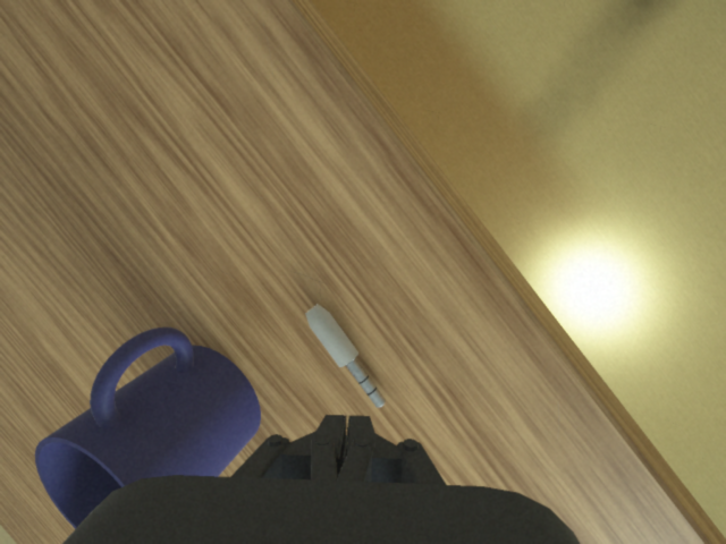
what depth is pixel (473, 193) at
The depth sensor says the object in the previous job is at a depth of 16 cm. It's 85.3 cm away.
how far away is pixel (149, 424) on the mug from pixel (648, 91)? Roughly 85 cm in a straight line.
